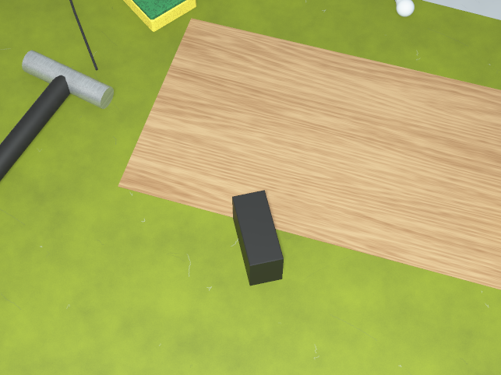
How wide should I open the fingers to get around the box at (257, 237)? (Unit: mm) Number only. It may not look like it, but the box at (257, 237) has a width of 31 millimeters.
31
